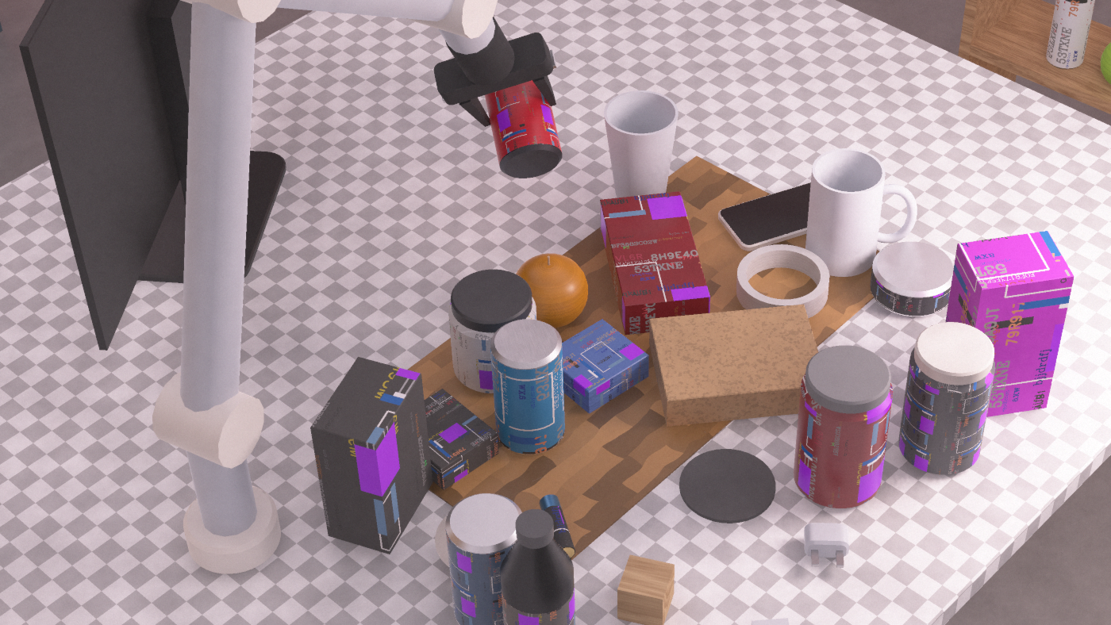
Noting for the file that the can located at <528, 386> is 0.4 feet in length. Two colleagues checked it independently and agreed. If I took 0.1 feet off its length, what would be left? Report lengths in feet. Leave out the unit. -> 0.3
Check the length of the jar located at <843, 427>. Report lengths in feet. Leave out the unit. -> 0.5
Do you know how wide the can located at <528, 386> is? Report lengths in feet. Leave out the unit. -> 0.2
